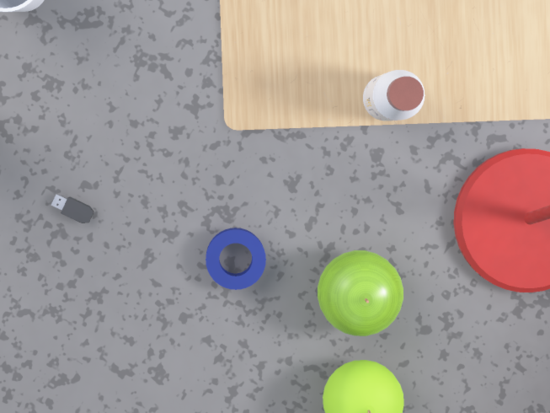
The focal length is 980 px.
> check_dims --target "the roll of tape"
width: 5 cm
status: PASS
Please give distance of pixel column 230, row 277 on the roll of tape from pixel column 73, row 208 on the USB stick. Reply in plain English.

14 cm

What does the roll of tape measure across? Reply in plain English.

5 cm

